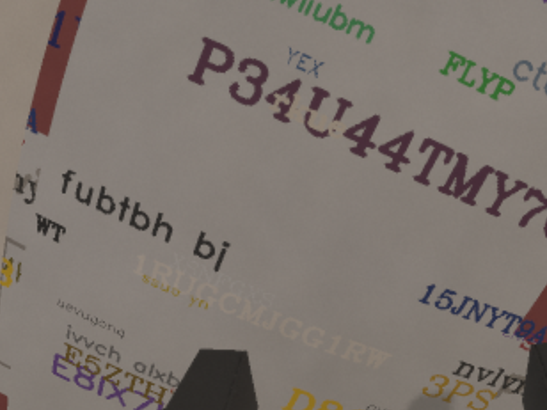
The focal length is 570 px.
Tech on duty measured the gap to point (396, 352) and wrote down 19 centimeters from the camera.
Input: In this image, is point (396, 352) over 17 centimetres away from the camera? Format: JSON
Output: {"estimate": true}
